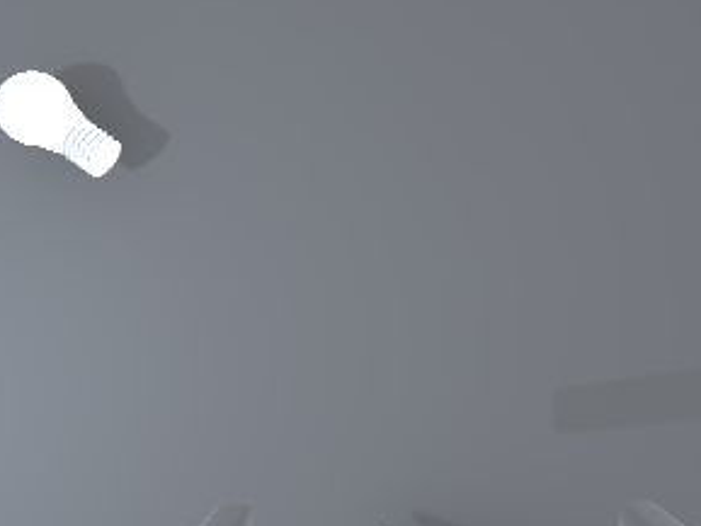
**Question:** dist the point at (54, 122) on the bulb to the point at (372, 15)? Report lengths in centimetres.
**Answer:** 9.1 cm.

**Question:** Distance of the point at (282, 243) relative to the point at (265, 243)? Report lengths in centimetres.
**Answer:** 0.5 cm.

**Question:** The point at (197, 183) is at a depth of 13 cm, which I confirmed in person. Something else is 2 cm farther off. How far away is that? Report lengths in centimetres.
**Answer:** 15 cm.

